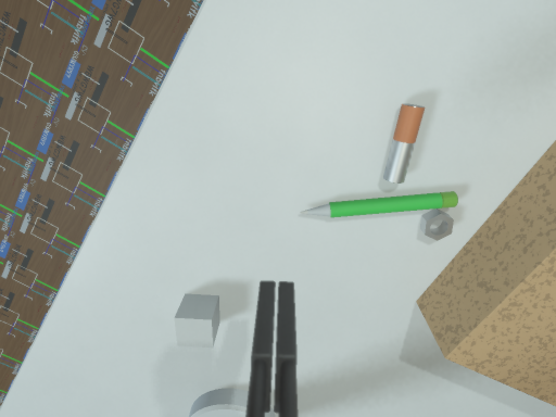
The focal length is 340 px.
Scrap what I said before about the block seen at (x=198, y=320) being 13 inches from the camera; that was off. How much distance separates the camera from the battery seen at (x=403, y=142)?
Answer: 8 inches
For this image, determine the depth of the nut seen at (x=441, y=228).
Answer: 10 inches
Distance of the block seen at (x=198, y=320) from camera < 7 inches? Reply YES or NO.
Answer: NO
